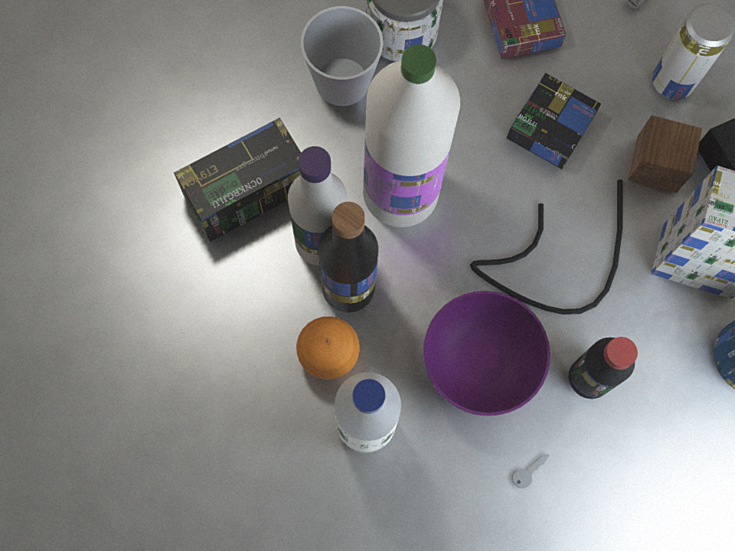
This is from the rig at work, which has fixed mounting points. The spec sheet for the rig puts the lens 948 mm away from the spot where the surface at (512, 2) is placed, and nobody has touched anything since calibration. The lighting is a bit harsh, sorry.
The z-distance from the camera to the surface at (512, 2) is 948 mm.
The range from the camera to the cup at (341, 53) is 943 mm.
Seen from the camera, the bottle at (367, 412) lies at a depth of 714 mm.
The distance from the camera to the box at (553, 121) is 913 mm.
